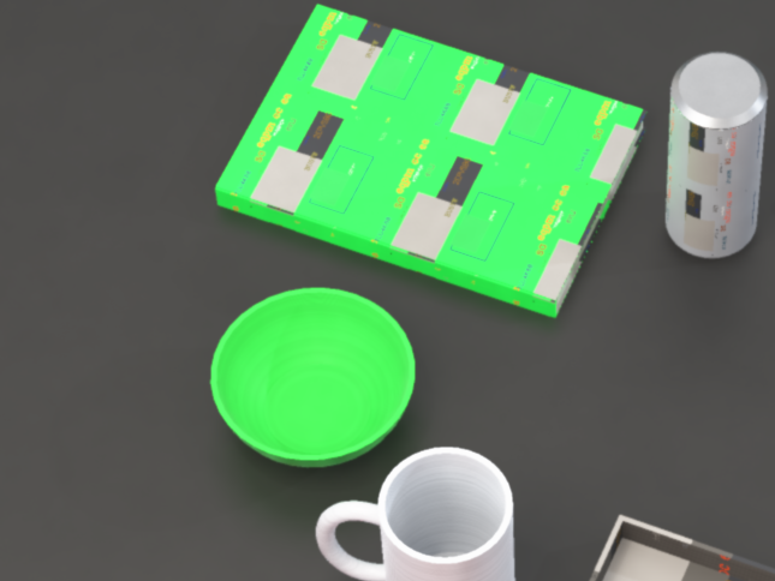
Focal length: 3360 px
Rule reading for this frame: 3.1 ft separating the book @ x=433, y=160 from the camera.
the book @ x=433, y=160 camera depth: 3.1 ft
